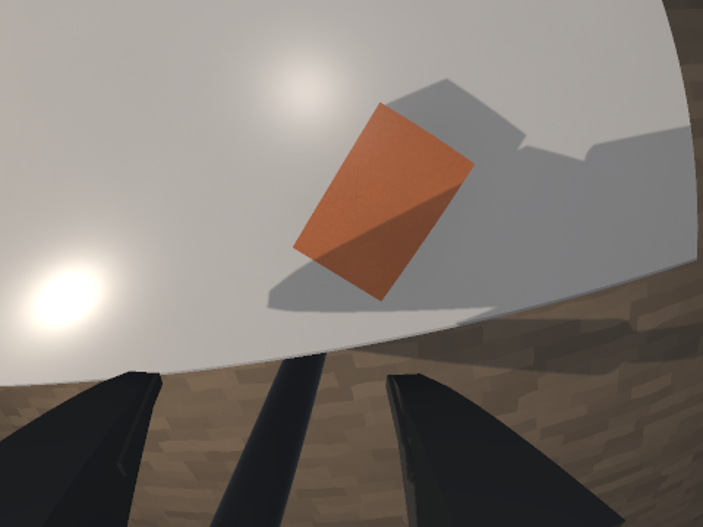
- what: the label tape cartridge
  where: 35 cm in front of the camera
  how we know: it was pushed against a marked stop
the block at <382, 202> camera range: 9 cm
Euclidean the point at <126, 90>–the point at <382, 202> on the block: 8.3 cm
